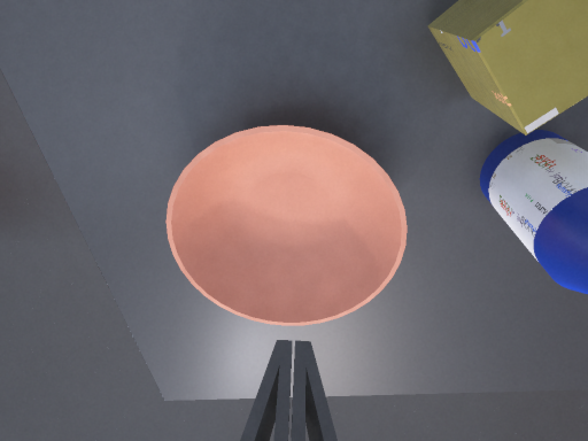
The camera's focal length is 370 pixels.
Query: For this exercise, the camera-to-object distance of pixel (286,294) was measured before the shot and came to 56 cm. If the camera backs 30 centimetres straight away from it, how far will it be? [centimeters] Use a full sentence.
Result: It works out to 86 centimetres.
